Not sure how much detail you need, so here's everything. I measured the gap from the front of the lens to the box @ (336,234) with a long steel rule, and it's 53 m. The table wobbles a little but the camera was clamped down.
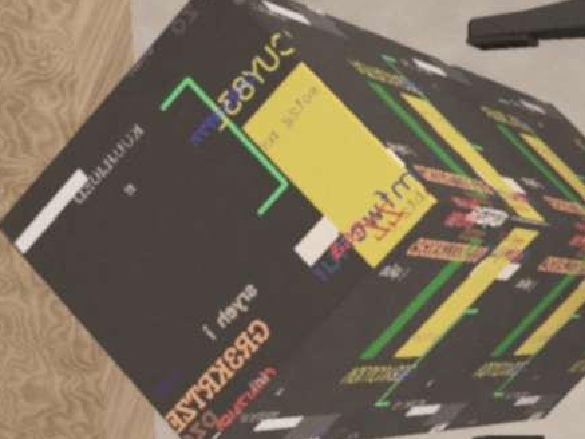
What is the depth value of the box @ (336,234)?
That 53 m doesn't fit this picture. I'd estimate 0.354 m.
